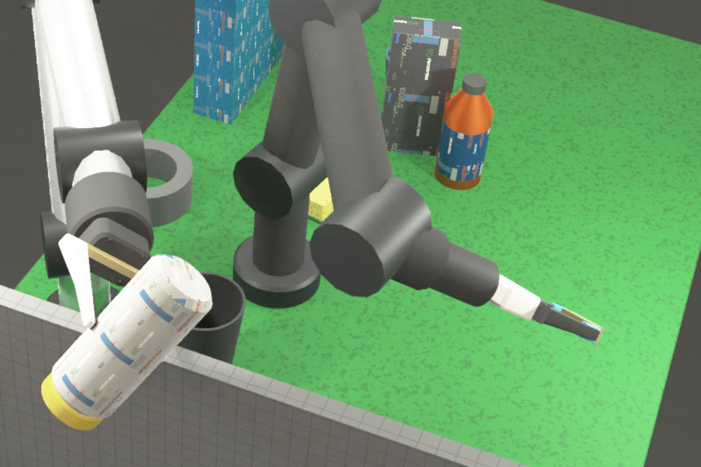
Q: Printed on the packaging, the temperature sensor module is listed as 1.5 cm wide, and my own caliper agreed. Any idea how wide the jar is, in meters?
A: 0.059 m
